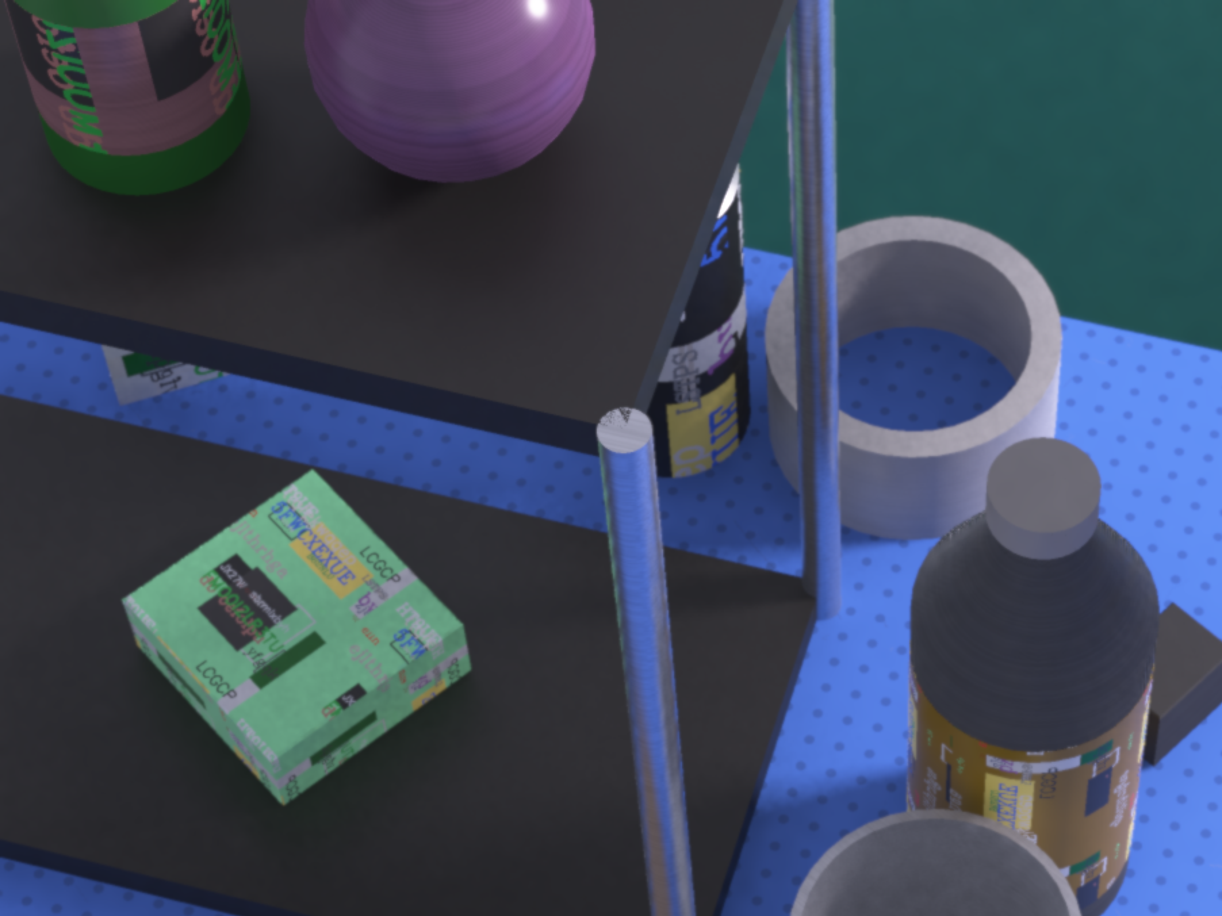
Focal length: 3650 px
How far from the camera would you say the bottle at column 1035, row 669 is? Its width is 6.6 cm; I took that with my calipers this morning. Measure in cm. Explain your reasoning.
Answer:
True size ≈ 6.6 cm (as stated)
Edge pixels: (910, 663), (1149, 692)
Size in the image = √((1149 - 910)² + (692 - 663)²) = 241 px
Distance from the camera = focal length × true size / size in the image = 3650 × 6.6 / 241 = 100.0 cm
